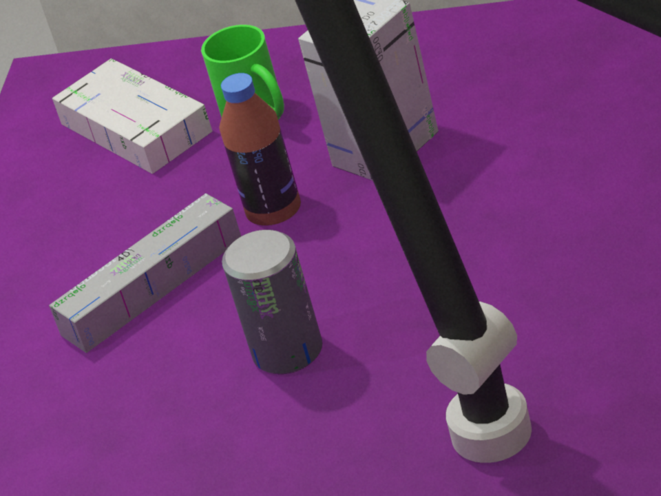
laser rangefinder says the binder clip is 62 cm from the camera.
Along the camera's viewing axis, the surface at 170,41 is 236 cm out.
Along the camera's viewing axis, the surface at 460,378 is 170 cm out.
